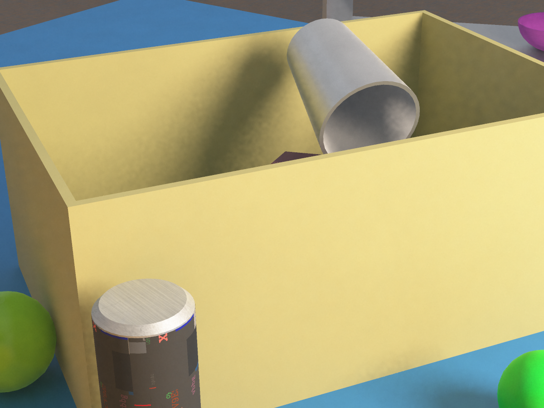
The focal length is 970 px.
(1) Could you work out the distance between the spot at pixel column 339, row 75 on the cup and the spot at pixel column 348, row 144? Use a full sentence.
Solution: As the crow flies, the spot at pixel column 339, row 75 on the cup to the spot at pixel column 348, row 144 is 6.7 cm.
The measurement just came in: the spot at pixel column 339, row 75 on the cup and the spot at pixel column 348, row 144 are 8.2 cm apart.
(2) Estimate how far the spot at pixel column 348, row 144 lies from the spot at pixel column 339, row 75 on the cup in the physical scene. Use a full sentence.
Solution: Taking depth into account, the spot at pixel column 339, row 75 on the cup and the spot at pixel column 348, row 144 are 8.2 cm apart.
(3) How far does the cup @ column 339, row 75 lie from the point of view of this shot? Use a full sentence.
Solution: The range from the camera to the cup @ column 339, row 75 is 84.9 cm.
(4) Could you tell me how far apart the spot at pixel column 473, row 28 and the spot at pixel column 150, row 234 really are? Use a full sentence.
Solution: The direct distance between the spot at pixel column 473, row 28 and the spot at pixel column 150, row 234 works out to 207.6 cm.
